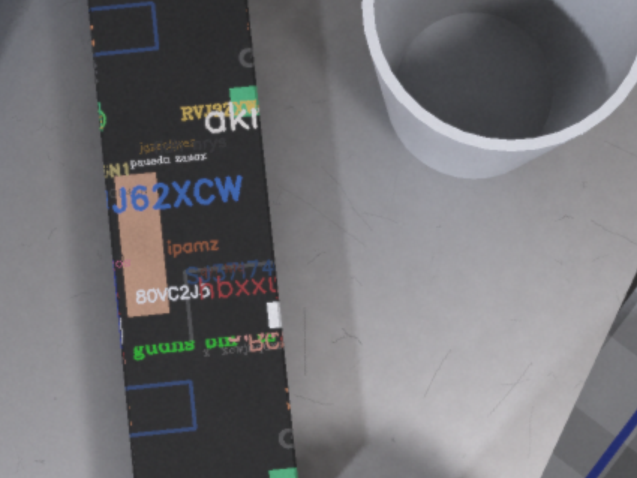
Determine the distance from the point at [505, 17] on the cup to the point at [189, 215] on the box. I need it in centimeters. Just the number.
12.2
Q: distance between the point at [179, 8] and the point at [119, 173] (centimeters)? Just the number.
5.2
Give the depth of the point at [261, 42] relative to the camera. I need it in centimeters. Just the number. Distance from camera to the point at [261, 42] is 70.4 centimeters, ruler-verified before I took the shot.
70.4
